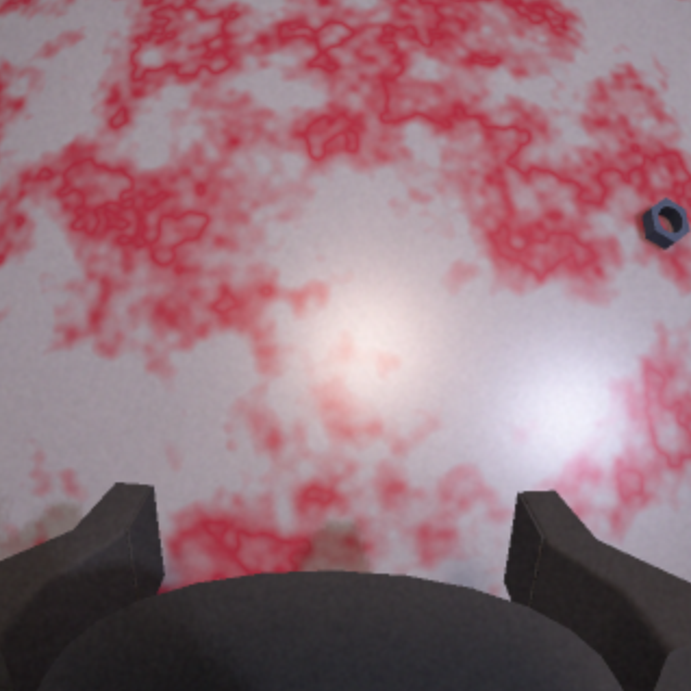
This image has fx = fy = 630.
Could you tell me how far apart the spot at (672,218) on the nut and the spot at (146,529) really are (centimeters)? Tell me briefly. 21.2 cm
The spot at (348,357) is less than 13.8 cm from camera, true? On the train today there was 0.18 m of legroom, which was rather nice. No
